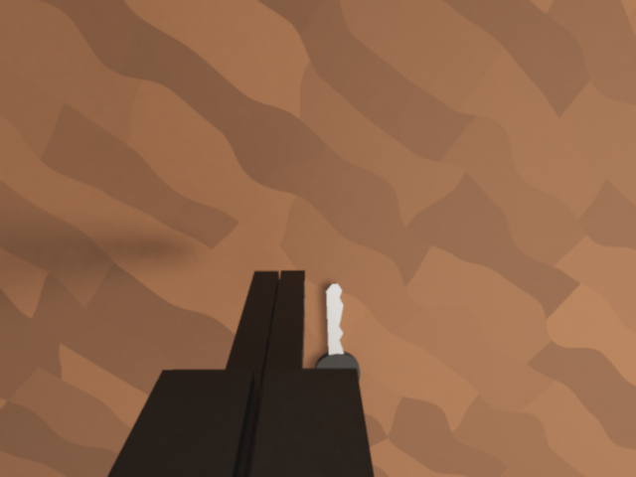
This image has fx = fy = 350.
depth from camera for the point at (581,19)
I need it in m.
0.13 m

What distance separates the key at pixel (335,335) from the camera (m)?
0.153 m

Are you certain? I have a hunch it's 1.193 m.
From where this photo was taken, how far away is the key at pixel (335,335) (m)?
0.153 m

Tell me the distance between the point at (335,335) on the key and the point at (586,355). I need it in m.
0.119 m

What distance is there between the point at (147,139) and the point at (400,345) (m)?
0.137 m

